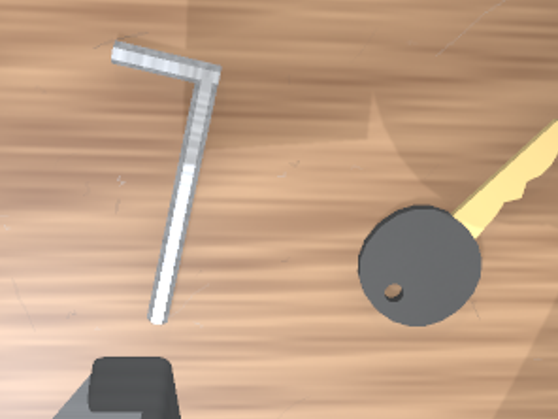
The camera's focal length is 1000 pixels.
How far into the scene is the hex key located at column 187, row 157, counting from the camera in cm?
19.3
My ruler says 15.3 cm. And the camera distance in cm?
15.3
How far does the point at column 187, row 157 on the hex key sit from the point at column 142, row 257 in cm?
1.9
